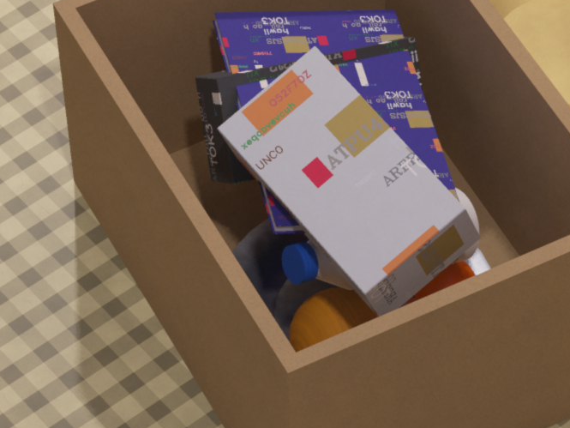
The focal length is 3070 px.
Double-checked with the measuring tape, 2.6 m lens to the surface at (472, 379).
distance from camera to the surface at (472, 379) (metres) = 2.6
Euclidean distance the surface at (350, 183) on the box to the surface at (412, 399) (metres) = 0.19
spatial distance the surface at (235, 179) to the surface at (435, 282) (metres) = 0.2
